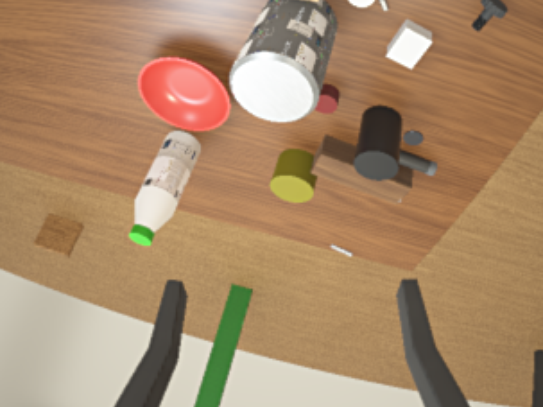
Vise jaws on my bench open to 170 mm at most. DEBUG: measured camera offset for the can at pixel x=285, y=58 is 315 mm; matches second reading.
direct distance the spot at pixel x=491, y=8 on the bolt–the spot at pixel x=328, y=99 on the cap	196 mm
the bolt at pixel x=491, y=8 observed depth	310 mm
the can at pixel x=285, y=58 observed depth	315 mm
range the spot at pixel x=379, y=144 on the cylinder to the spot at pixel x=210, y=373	2611 mm
